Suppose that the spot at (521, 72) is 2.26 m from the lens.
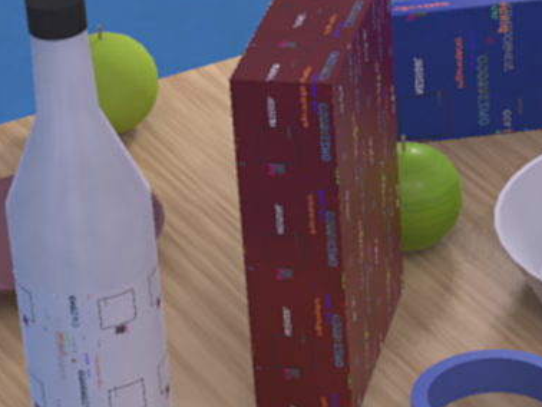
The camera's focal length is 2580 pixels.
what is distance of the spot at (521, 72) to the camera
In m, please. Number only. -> 2.26
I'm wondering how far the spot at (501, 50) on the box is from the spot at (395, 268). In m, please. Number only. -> 0.31
